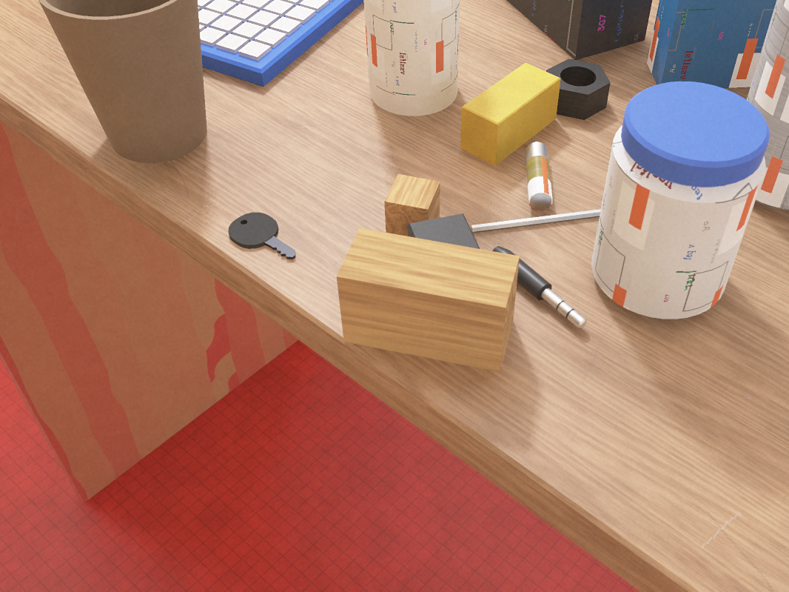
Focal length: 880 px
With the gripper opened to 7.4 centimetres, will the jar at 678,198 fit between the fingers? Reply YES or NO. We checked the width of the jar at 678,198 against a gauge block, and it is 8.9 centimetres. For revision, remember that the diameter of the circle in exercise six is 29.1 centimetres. NO
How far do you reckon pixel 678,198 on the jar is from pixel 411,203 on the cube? 19.4 centimetres
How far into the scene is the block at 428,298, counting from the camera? 51.8 centimetres
